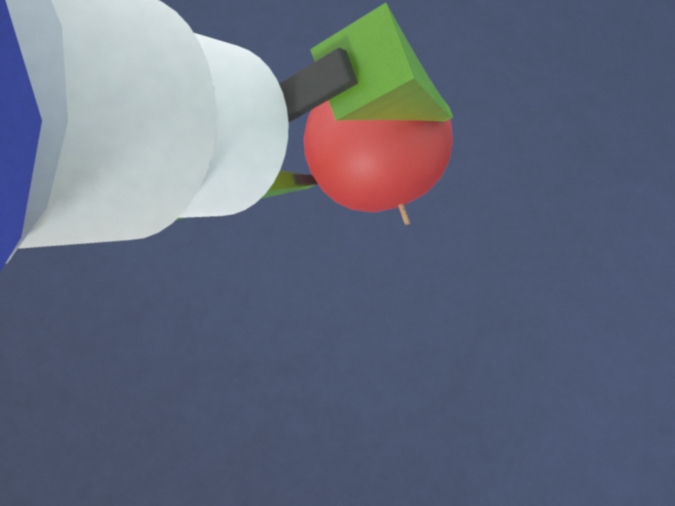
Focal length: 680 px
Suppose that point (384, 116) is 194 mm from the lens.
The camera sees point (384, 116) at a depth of 194 mm.
